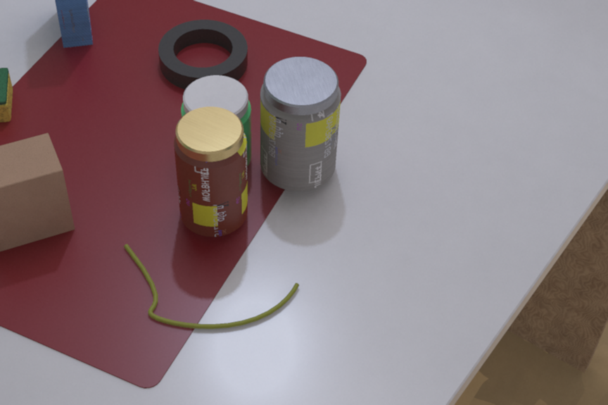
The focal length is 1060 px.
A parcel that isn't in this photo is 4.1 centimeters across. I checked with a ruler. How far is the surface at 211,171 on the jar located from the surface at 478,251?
~32 centimeters
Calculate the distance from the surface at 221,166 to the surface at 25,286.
Somewhere around 25 centimeters.
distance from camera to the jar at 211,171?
Close to 110 centimeters.
